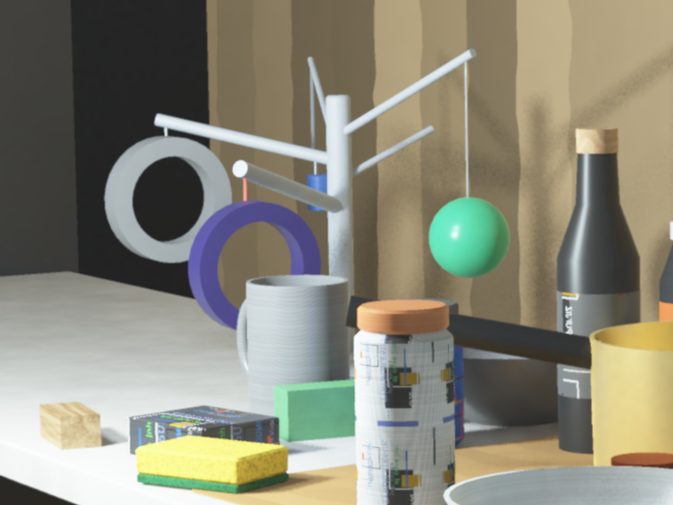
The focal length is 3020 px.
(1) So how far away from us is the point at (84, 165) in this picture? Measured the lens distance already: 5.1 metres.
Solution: 5.1 metres
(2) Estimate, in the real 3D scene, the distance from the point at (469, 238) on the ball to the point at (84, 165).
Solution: 2.7 metres
